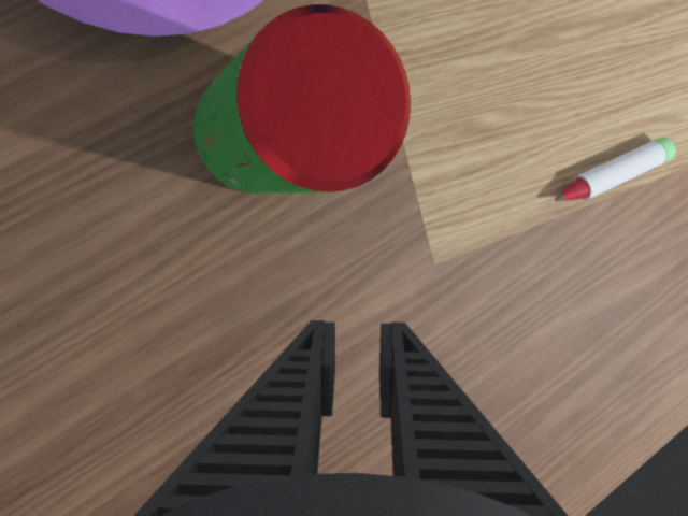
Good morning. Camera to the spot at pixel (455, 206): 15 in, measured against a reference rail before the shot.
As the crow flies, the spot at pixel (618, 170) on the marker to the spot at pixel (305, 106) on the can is 10.6 in.
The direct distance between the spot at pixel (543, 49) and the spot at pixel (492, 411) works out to 9.3 in.
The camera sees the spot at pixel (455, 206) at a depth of 15 in.
